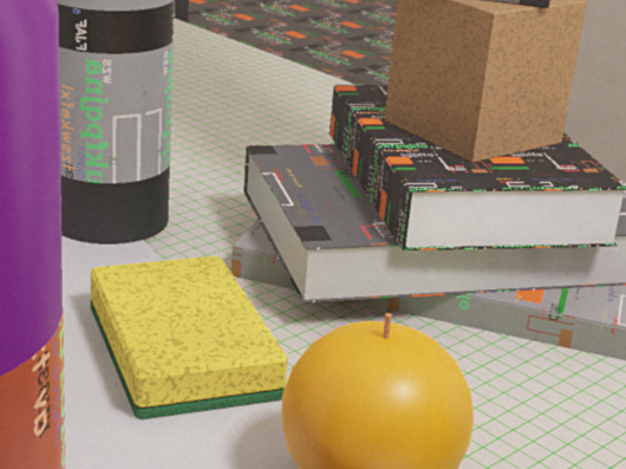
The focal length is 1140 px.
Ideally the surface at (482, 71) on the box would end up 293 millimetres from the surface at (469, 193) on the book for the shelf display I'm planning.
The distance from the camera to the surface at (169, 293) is 578 millimetres.
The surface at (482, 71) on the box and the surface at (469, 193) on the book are 66 millimetres apart.
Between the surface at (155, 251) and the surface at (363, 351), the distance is 262 millimetres.
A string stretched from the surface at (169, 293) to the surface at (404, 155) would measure 149 millimetres.
